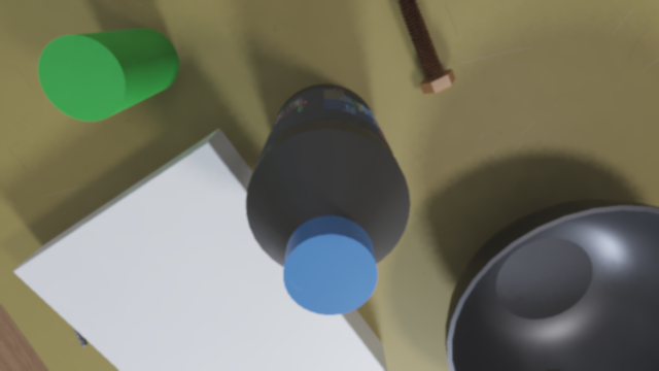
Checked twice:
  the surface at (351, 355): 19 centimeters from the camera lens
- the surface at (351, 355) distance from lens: 19 centimeters
